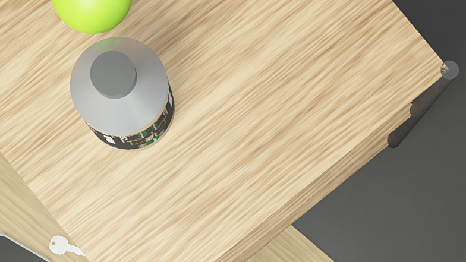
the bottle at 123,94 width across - 0.065 metres.
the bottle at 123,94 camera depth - 0.886 metres.
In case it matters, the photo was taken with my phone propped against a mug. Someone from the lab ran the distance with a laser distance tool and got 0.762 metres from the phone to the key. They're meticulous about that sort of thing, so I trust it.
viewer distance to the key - 0.762 metres.
